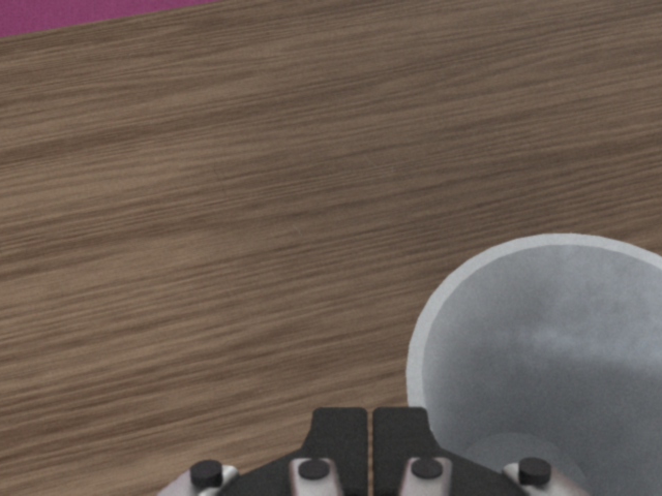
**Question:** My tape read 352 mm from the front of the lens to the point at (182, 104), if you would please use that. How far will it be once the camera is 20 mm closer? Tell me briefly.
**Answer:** That would be 332 mm.

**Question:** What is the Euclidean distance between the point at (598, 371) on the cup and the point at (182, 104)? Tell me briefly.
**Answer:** Straight line: 238 mm.

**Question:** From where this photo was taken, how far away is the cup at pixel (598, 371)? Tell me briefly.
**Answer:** 201 mm from the camera.

